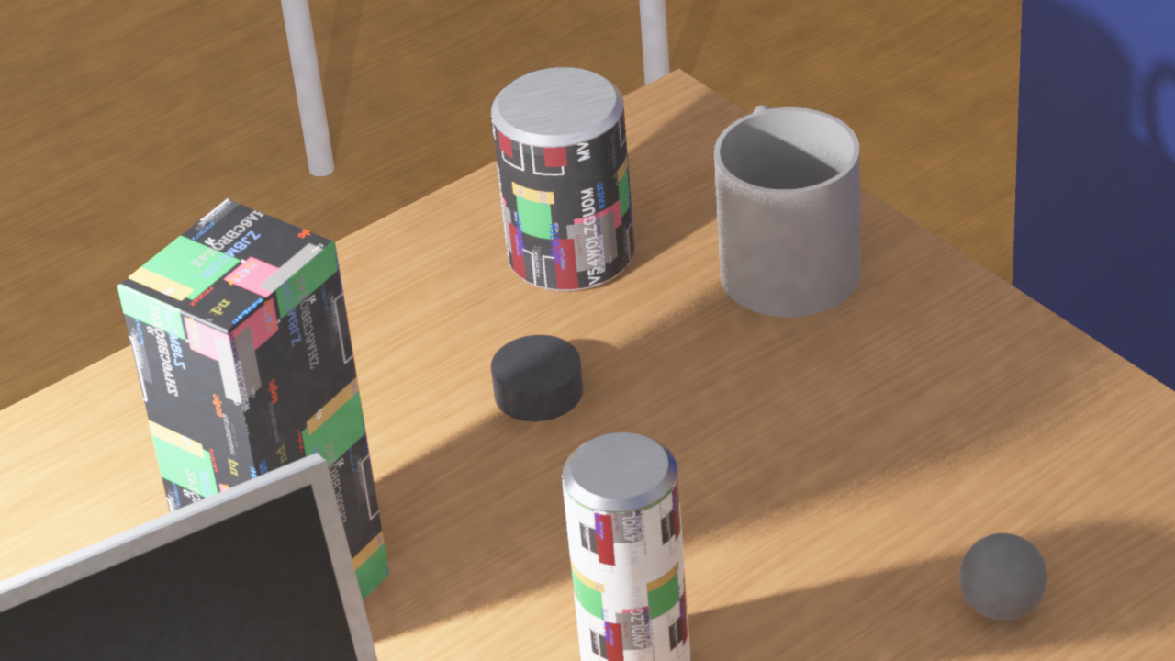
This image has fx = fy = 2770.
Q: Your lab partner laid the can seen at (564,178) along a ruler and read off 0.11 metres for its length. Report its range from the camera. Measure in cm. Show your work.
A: Actual size ≈ 11.0 cm (your figure)
Edges: (554, 68), (572, 291)
Apparent size = √((572 - 554)² + (291 - 68)²) = 224 px
Distance = focal length × actual size / apparent size = 2770 × 11.0 / 224 = 136.0 cm
